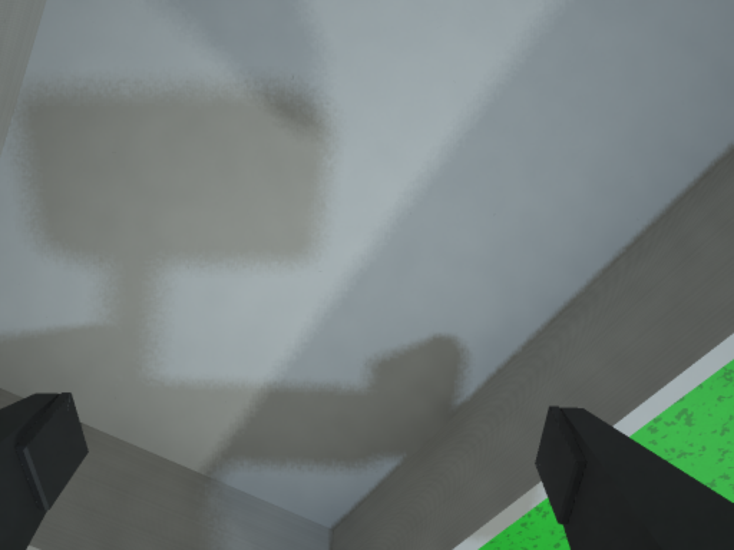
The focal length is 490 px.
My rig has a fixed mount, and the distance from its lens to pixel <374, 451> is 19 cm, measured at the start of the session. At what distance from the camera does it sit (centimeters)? 19 cm
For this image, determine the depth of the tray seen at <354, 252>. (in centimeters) about 15 cm
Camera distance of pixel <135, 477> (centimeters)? about 18 cm
